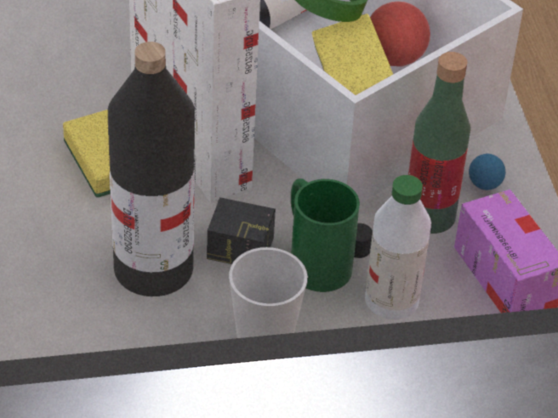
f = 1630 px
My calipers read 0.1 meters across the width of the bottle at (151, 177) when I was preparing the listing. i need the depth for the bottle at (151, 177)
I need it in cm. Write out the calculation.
True size = 10.0 cm, as given
Edge pixels: (110, 169), (194, 169)
Apparent size = 194 − 110 = 84 px
Distance from the camera = focal length × true size ÷ apparent size = 1630 × 10.0 ÷ 84 = 194.0 cm
